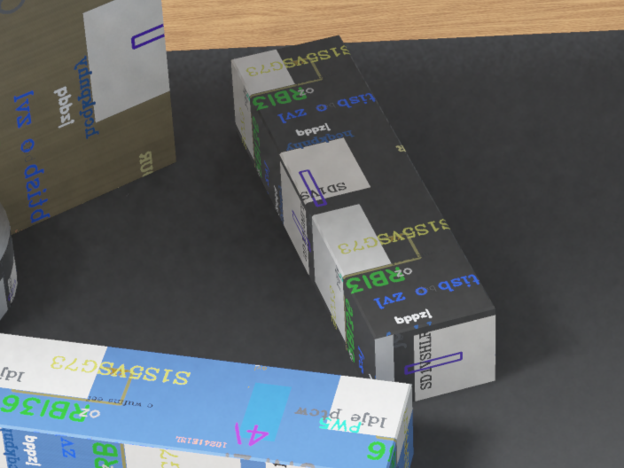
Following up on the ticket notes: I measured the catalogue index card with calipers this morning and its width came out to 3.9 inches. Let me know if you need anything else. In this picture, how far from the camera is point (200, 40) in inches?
130.1
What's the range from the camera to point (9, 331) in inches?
43.5
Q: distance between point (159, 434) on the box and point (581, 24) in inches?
92.3
